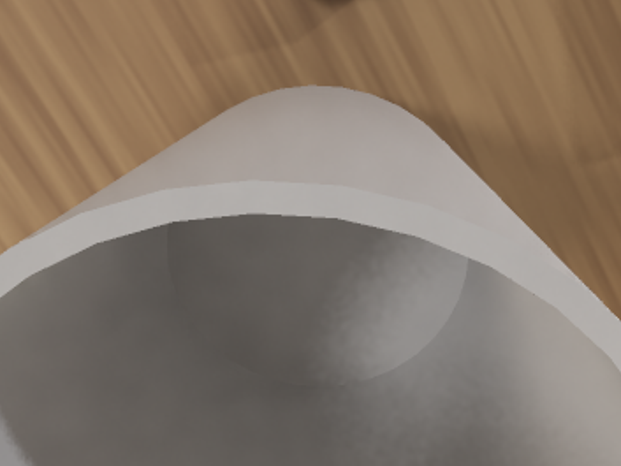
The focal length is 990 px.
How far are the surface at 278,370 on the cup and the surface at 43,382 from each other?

Approximately 6 centimetres.

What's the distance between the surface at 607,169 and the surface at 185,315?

Approximately 8 centimetres.

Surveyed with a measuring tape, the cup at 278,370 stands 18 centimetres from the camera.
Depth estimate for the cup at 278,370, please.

18 centimetres.

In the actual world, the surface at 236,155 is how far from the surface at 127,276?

Approximately 7 centimetres.

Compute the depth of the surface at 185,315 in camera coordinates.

Approximately 18 centimetres.

